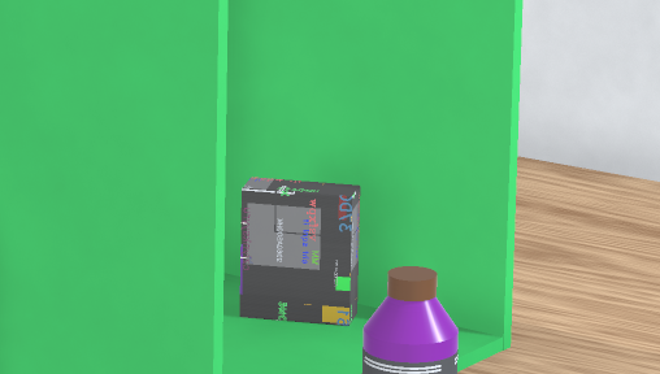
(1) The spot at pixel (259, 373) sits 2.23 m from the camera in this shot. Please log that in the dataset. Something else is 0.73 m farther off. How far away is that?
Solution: 2.96 m
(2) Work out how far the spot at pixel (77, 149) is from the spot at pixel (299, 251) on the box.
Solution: 0.24 m
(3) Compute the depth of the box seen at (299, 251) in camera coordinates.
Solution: 2.3 m
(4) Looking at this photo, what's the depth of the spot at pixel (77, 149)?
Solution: 2.09 m
